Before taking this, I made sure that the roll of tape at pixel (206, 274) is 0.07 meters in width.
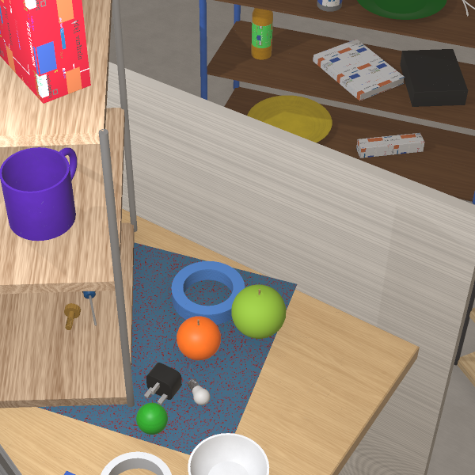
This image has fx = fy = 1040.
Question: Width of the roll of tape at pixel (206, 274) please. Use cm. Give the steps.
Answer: Actual size: about 7.0 cm (from the question)
No estimate is needed, so the answer is 7.0 cm.
